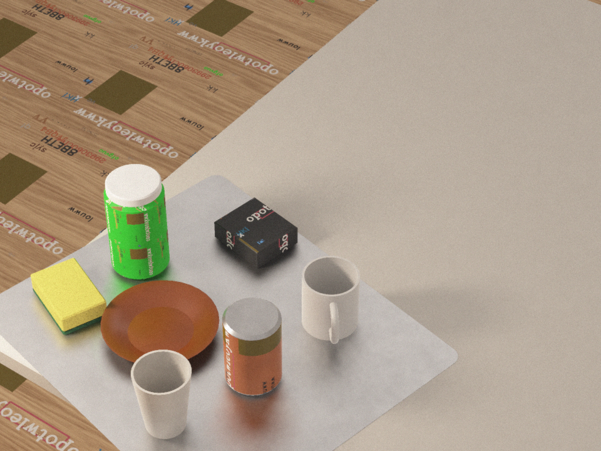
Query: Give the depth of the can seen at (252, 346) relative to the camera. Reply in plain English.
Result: Estimated at 1.81 metres.
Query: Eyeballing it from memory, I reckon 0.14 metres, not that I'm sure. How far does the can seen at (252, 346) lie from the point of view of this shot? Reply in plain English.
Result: That's 1.81 metres.
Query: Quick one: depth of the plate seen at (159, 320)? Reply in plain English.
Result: Roughly 1.97 metres.
